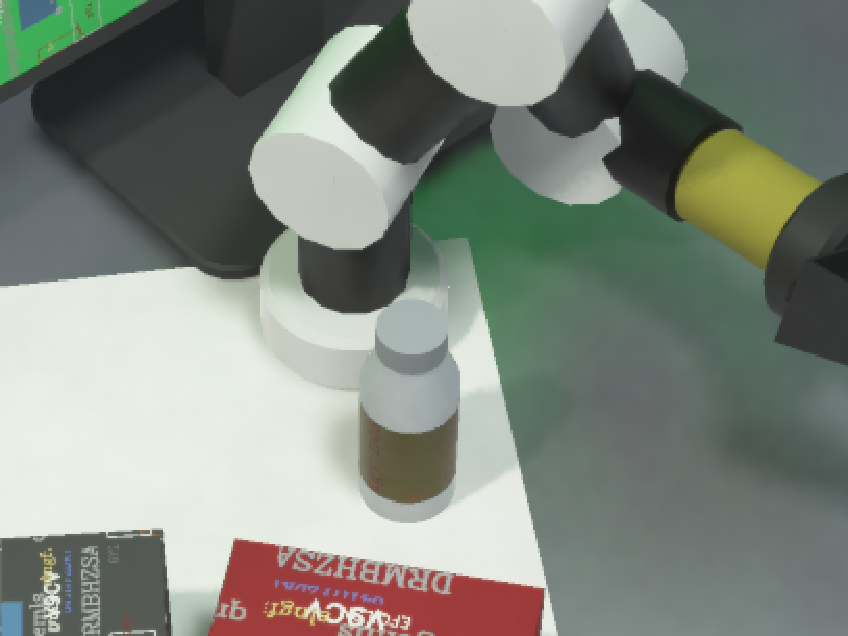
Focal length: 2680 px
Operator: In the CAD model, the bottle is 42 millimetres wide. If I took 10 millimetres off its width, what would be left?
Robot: 32 millimetres
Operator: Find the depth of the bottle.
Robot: About 1118 millimetres
